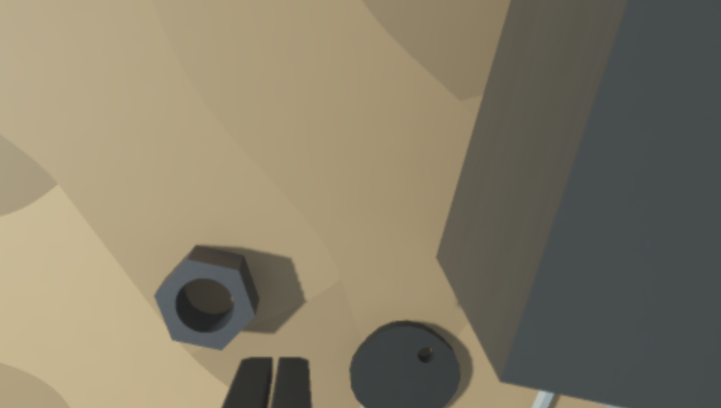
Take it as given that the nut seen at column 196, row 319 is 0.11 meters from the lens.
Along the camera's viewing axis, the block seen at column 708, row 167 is 0.068 meters out.
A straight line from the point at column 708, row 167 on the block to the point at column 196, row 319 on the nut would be 0.08 meters long.
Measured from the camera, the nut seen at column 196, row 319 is 0.11 meters away.
